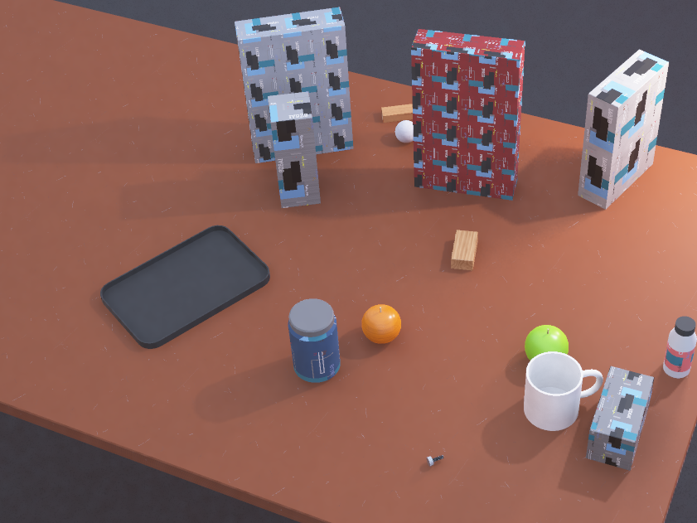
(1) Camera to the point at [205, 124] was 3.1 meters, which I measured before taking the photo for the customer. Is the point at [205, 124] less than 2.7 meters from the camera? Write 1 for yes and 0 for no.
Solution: 0
